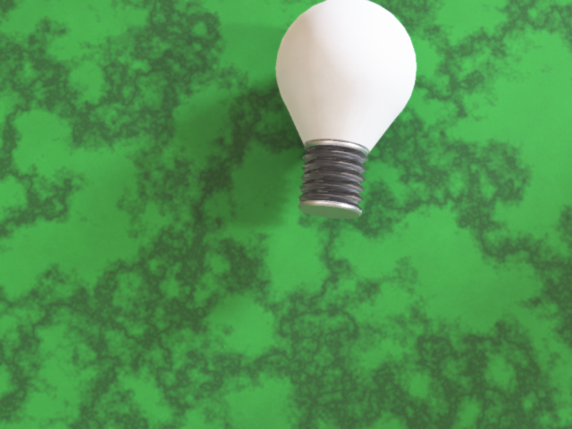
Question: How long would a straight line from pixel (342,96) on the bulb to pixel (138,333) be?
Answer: Straight line: 12.8 centimetres.

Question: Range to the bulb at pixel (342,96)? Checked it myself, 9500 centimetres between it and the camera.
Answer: About 35.9 centimetres, going by the photo. Is 9500 centimetres a typo?

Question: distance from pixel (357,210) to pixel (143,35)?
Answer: Around 12.8 centimetres.

